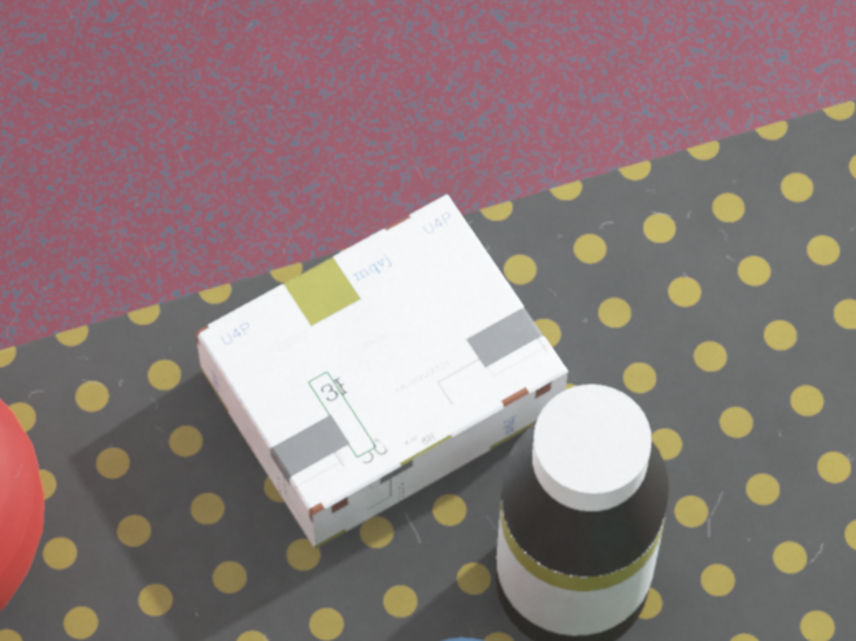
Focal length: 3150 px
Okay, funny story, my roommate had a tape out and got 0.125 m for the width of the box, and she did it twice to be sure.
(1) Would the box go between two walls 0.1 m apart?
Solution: No.
